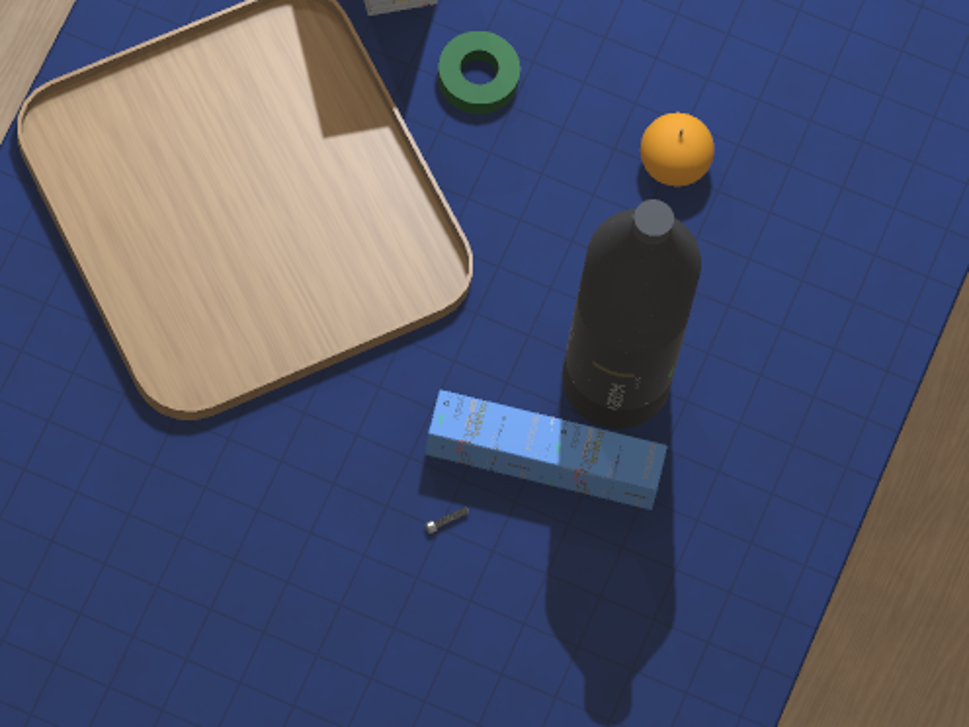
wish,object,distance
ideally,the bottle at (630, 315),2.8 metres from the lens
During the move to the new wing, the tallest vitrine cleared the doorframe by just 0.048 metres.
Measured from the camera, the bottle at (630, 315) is 3.8 metres away.
